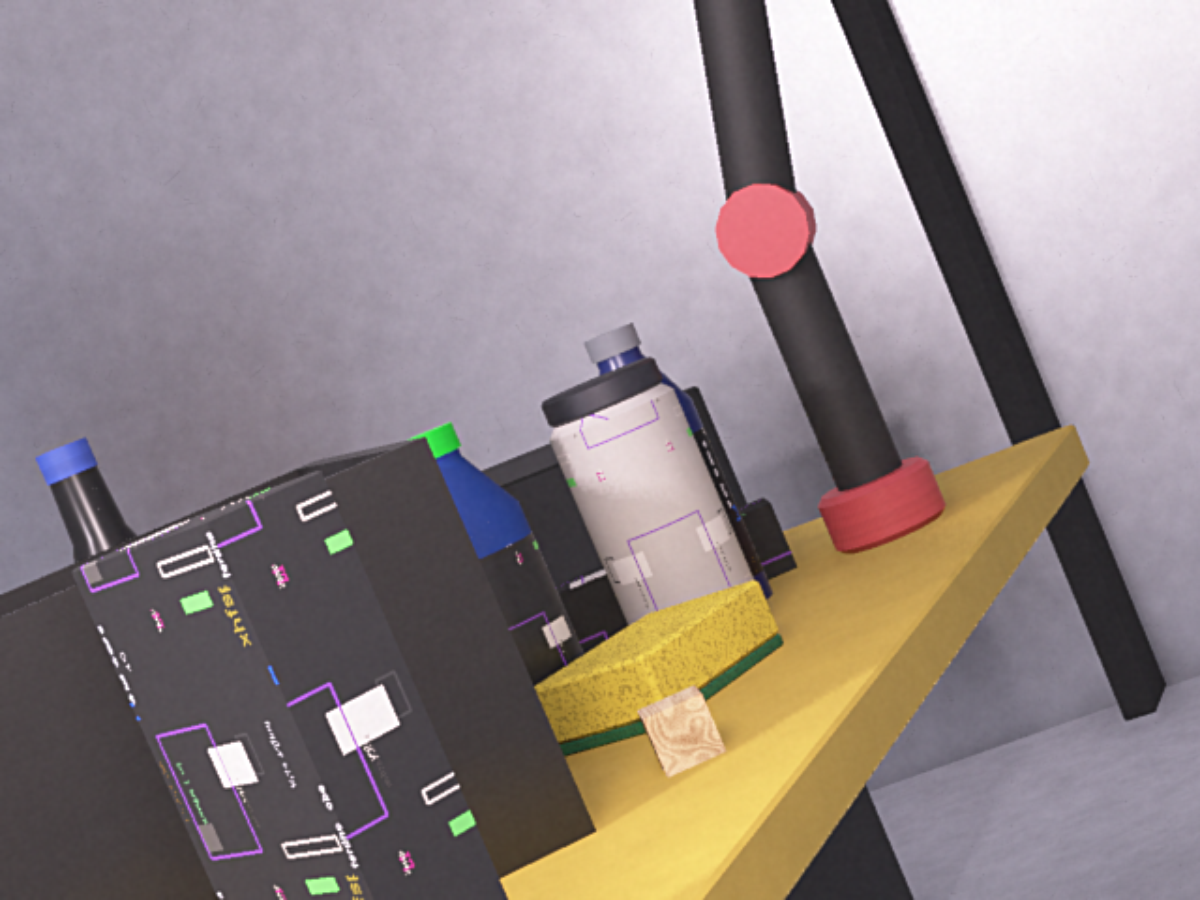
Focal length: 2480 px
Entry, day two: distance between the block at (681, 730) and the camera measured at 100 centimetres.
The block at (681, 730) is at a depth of 100 centimetres.
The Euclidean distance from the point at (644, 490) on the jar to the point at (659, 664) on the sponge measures 14.8 centimetres.
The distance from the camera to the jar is 123.6 centimetres.
